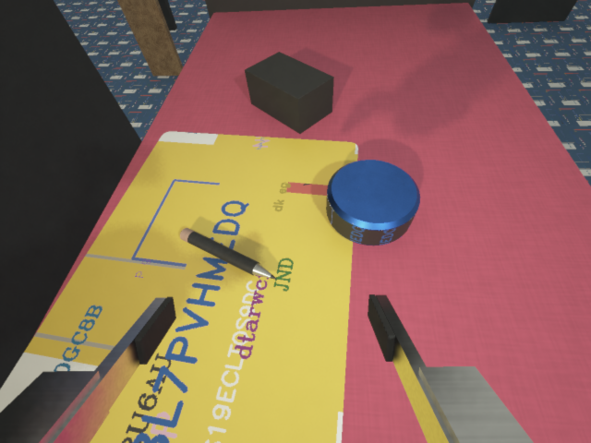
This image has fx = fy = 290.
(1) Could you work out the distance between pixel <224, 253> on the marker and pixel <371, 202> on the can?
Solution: Approx. 5.5 inches
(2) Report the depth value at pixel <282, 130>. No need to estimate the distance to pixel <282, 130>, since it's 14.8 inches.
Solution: 14.8 inches
